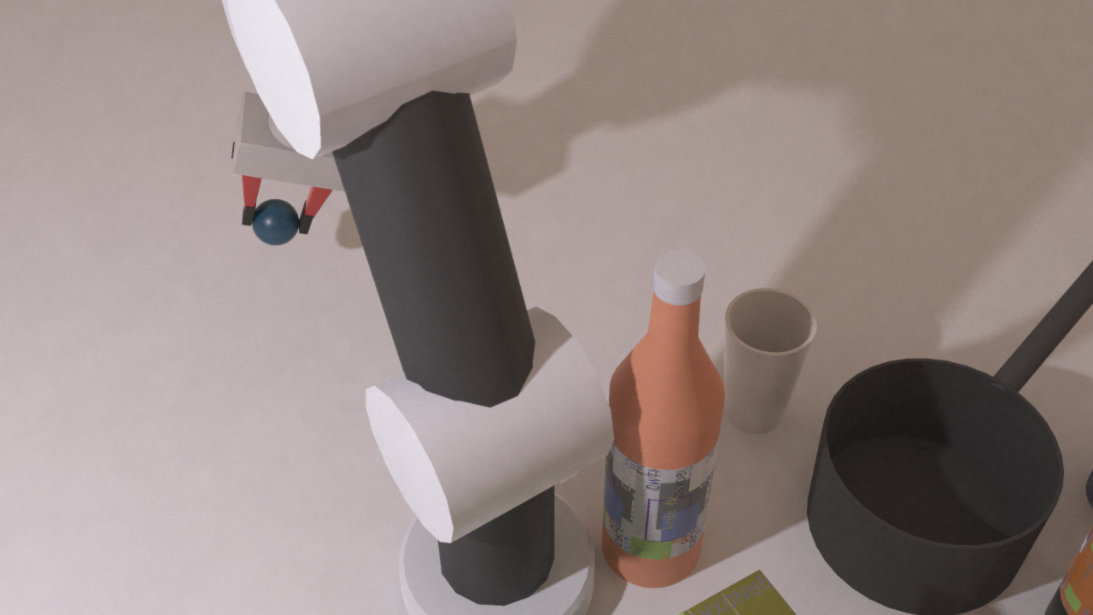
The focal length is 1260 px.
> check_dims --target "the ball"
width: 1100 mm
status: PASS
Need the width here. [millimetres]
I think there's been a mix-up: it looks like 38 mm, not 1100 mm.
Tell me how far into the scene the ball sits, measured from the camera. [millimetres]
About 1053 mm.
